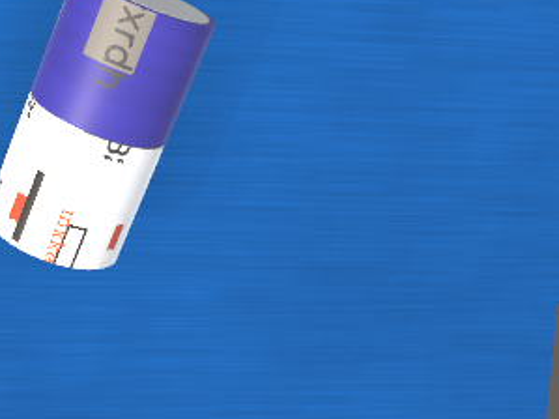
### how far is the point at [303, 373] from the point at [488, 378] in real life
The direct distance between the point at [488, 378] and the point at [303, 373] works out to 56 millimetres.

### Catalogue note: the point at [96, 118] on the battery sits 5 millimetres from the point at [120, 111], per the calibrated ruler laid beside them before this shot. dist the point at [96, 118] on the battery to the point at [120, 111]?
Straight-line distance, the point at [96, 118] on the battery to the point at [120, 111]: 5 millimetres.

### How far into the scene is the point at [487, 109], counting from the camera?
Seen from the camera, the point at [487, 109] lies at a depth of 252 millimetres.

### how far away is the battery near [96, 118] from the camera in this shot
Relative to the camera, the battery near [96, 118] sits at a depth of 197 millimetres.

